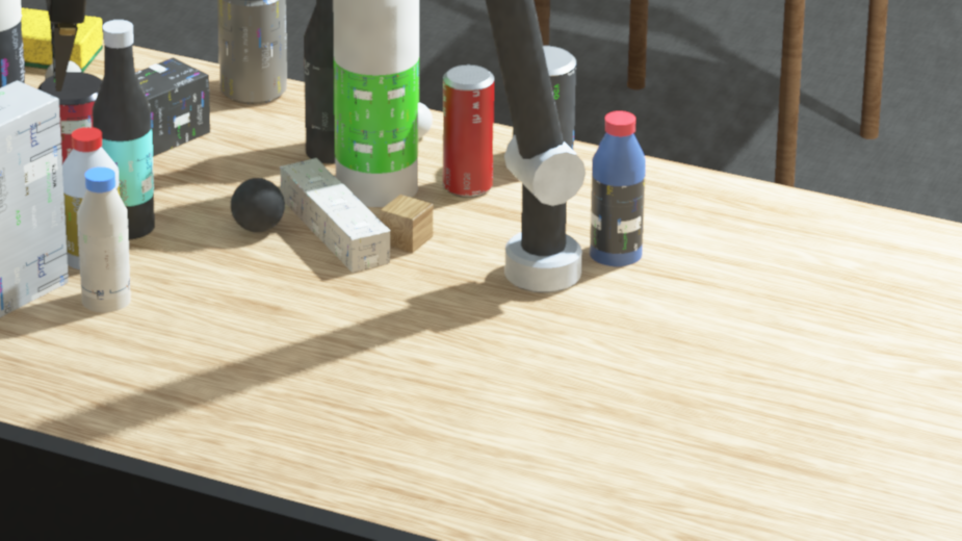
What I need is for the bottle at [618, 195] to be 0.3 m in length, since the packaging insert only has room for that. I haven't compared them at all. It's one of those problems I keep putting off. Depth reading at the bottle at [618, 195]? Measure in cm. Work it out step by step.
Real size ≈ 16.3 cm
Endpoints: (615, 266), (620, 112)
Size in the image = sqrt((620 - 615)^2 + (266 - 112)^2) = 154 px
Focal length ≈ 3380 px
Distance = focal length * real size / size in the image = 3380 * 16.3 / 154 = 357.8 cm
